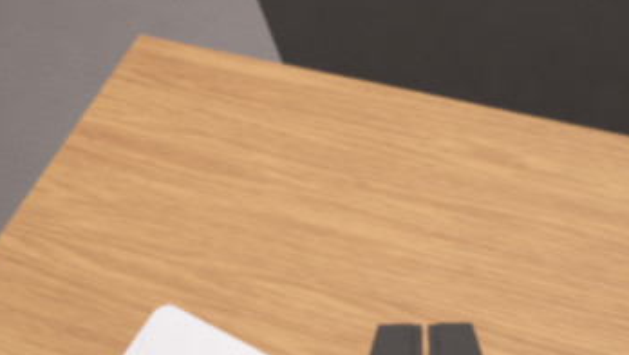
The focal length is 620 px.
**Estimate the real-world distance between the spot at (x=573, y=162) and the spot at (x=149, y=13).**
59.2 inches

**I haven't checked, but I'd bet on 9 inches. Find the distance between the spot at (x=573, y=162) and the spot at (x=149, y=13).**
59.2 inches

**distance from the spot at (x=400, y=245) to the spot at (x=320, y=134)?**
4.7 inches

